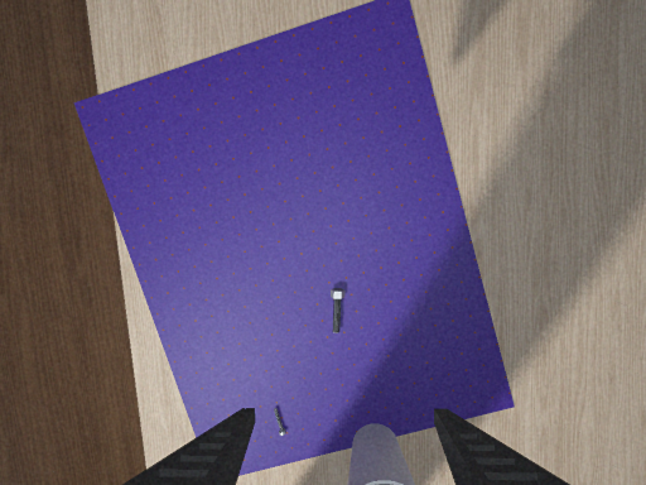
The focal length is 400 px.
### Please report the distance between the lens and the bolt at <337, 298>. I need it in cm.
About 40.2 cm.

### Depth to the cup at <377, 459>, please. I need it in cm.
Around 36.1 cm.

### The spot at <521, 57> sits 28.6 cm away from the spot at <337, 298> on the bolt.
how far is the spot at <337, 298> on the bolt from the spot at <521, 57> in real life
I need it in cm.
28.6 cm

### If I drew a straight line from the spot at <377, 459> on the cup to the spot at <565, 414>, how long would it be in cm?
21.3 cm

